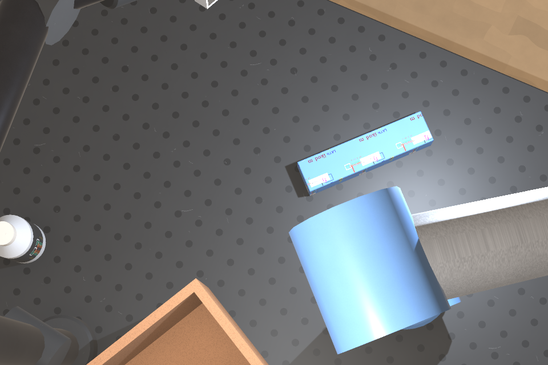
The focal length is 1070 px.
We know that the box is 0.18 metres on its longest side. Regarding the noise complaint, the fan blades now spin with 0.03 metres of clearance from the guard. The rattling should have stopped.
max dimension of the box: 0.18 metres
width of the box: 0.05 metres
